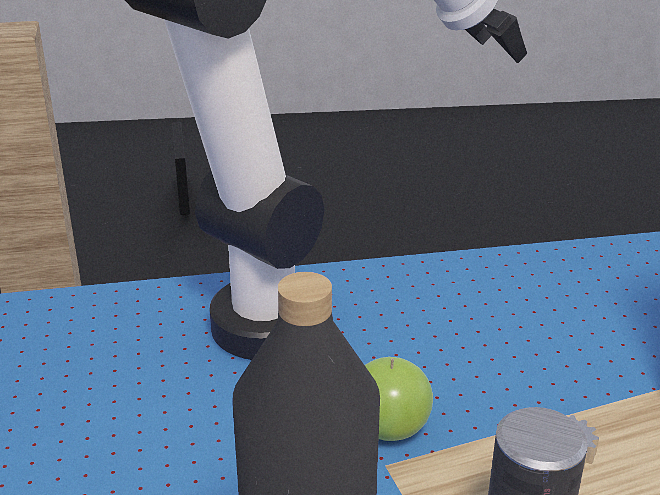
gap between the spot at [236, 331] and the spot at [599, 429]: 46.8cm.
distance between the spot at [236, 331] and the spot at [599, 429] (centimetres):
46.8
